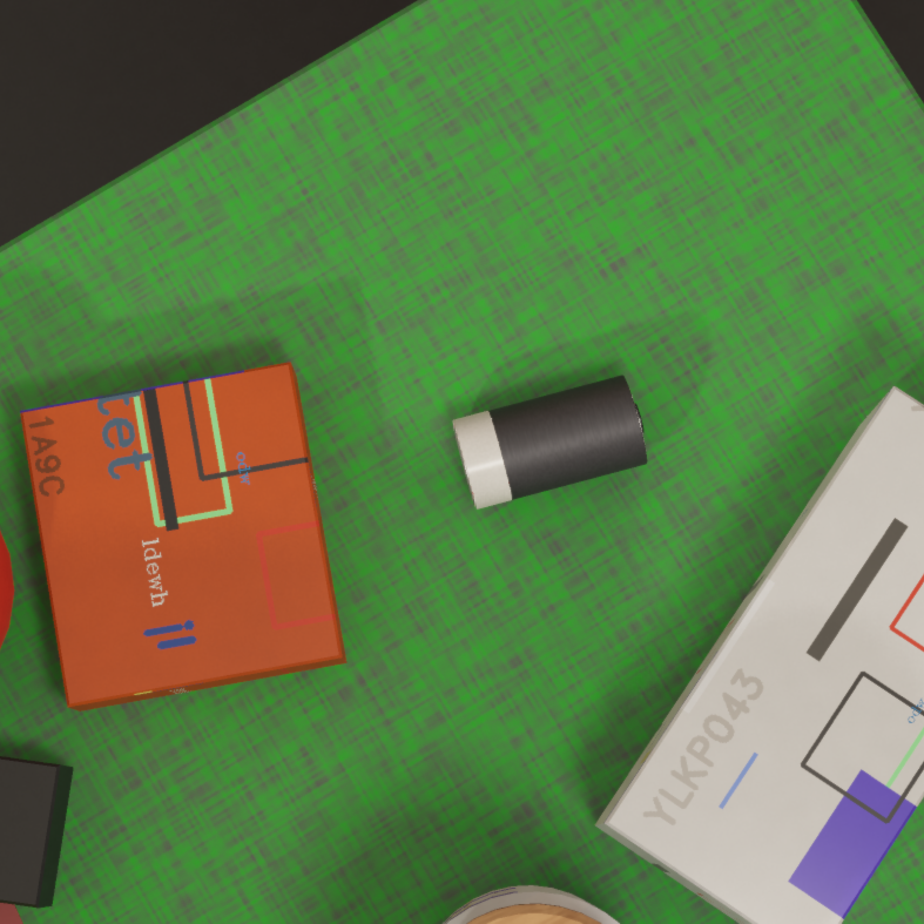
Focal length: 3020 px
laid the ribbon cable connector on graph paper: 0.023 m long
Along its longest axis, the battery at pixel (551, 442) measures 0.051 m.
